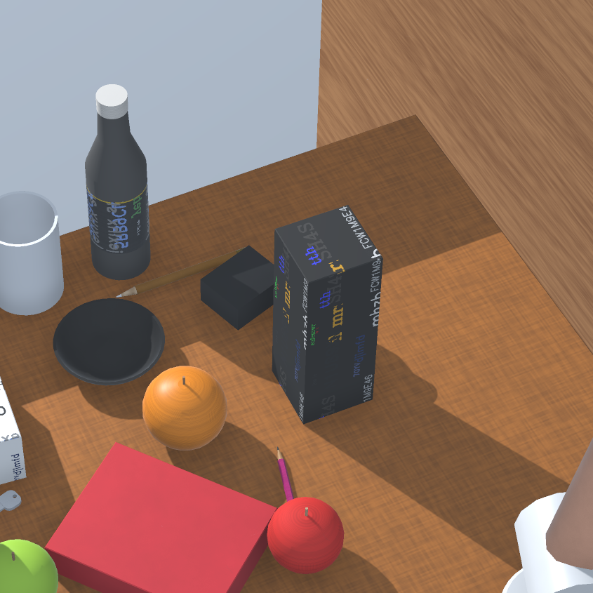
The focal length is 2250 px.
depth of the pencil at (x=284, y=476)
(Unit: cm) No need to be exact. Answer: 211 centimeters
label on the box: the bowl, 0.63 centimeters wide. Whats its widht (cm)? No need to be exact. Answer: That 0.63 centimeters doesn't fit this picture. I'd estimate 11 centimeters.
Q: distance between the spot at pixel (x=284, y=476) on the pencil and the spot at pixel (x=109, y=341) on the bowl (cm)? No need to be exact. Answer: 24 centimeters
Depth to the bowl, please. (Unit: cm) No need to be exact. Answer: 221 centimeters
